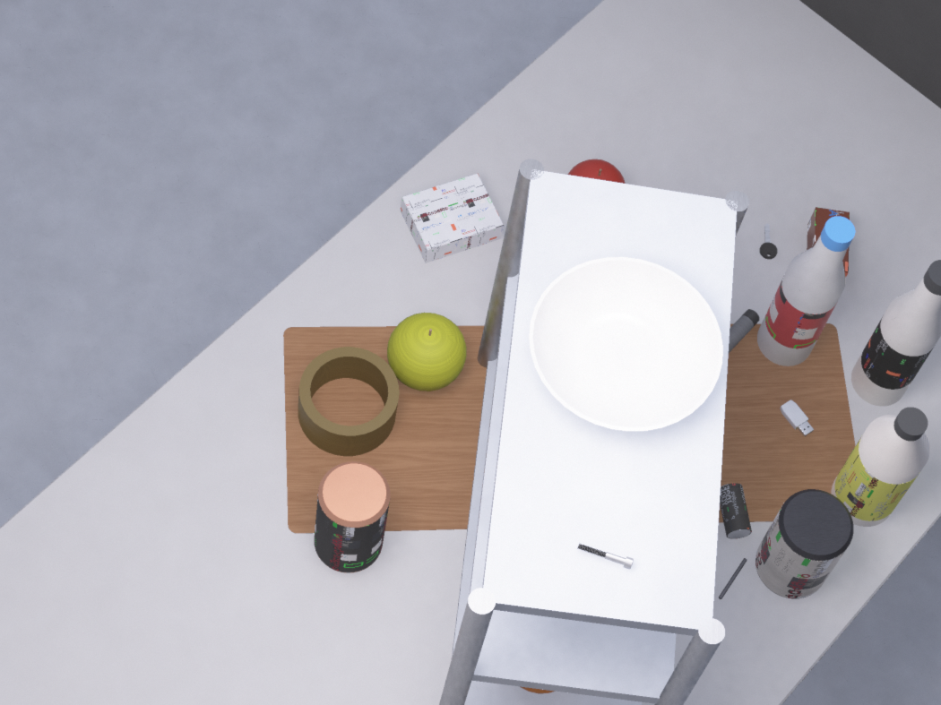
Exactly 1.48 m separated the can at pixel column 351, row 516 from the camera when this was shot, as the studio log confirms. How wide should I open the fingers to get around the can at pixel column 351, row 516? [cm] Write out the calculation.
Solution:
Distance from the camera = 148.0 cm (as stated)
Opposite edges: (316, 512), (385, 521)
Size in pixels = sqrt((385 - 316)^2 + (521 - 512)^2) = 70 px
Focal length ≈ 2090 px
Physical size = distance from the camera * size in pixels / focal length = 148.0 * 70 / 2090 = 5.0 cm
